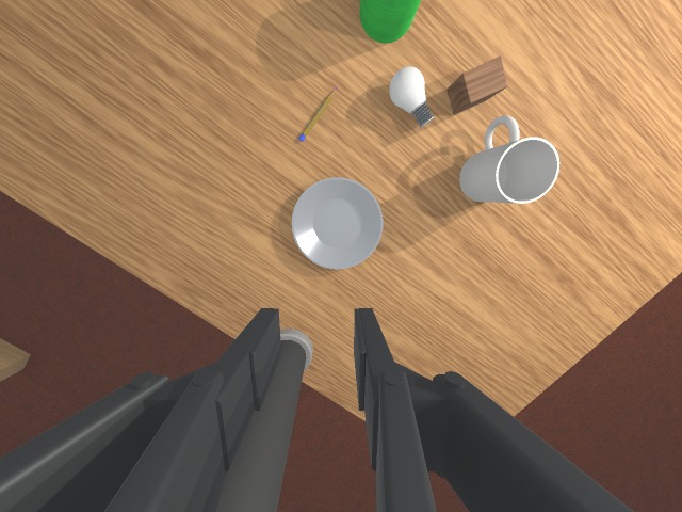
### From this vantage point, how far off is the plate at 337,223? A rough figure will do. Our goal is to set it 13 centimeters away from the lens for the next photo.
Approximately 41 centimeters

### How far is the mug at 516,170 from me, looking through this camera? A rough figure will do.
Approximately 38 centimeters

